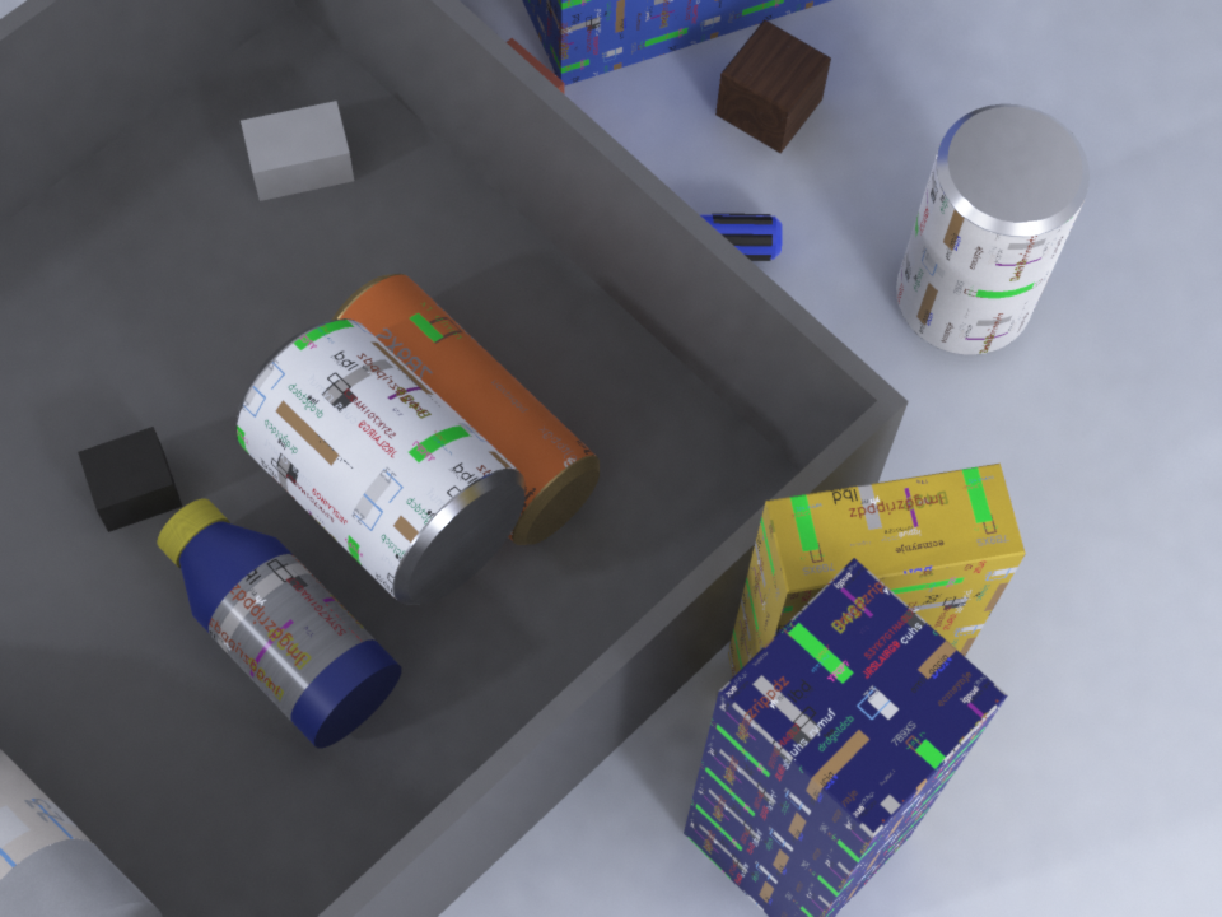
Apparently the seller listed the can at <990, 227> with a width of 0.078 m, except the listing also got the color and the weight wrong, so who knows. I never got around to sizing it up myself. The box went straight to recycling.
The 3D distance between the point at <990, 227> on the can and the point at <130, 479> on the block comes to 0.392 m.
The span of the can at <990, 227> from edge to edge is 0.064 m.
